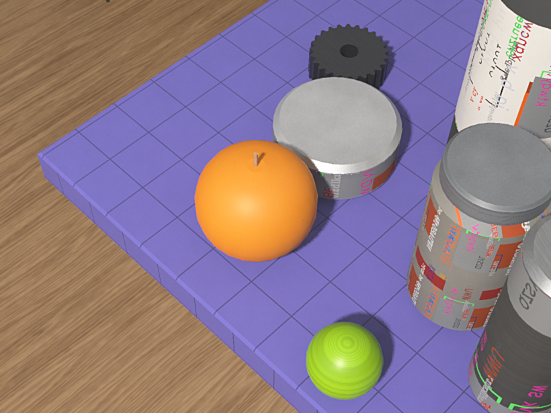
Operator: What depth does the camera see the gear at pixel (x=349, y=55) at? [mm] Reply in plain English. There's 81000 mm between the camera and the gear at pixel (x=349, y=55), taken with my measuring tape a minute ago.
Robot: That 81000 mm doesn't fit this picture. I'd estimate 632 mm.
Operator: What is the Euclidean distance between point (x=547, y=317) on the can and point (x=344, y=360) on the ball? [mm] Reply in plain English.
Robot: That's roughly 114 mm.
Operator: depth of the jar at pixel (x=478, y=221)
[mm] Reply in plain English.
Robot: I'd estimate 426 mm.
